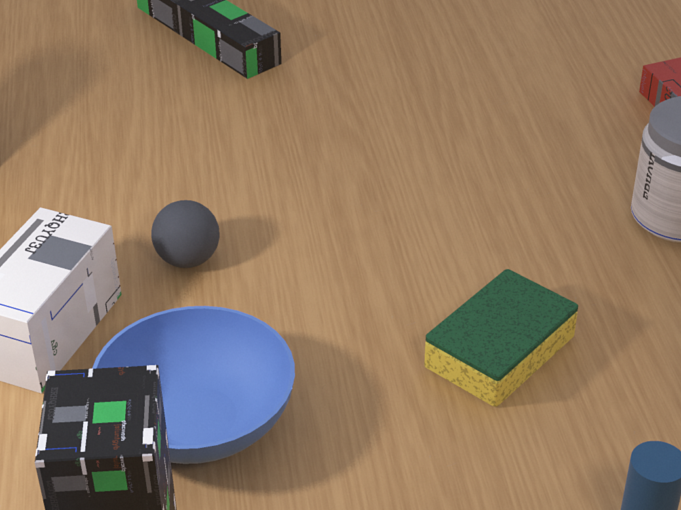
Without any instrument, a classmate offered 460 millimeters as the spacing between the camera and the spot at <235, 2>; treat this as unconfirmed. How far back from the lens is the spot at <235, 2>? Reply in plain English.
1491 millimeters or so.

